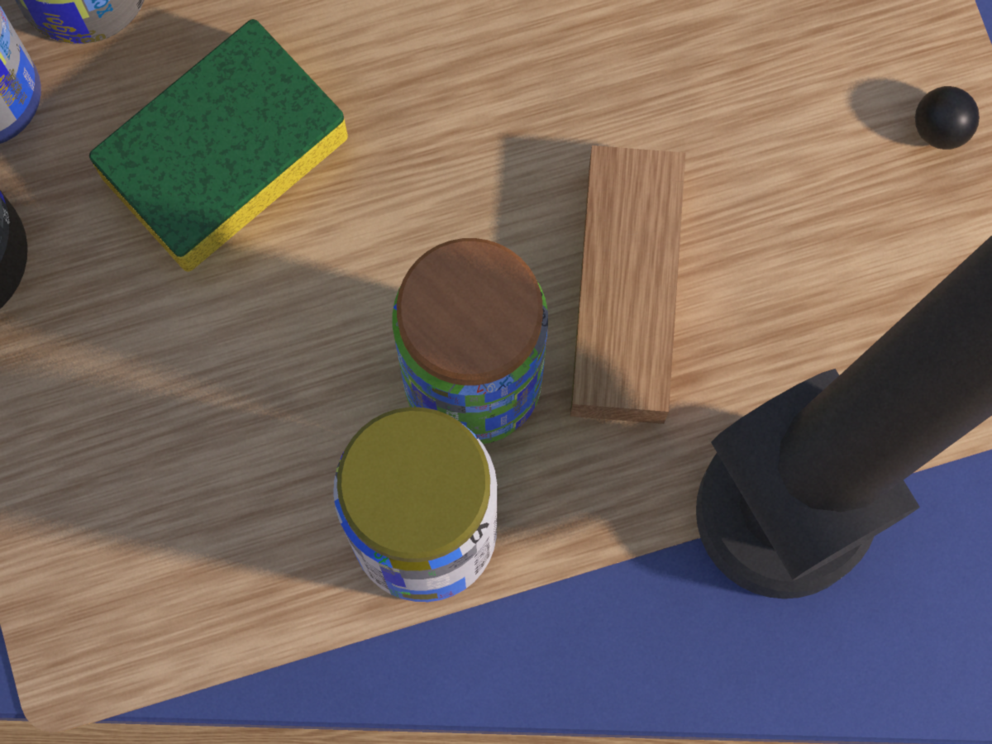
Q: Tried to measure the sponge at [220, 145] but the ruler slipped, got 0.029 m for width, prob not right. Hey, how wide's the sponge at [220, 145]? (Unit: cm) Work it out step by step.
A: Distance from the camera ≈ 100.5 cm
Endpoints: (171, 85), (271, 203)
Size in pixels = √((271 − 171)² + (203 − 85)²) = 155 px
Focal length ≈ 2120 px
Real size = distance from the camera × size in pixels / focal length = 100.5 × 155 / 2120 = 7.3 cm
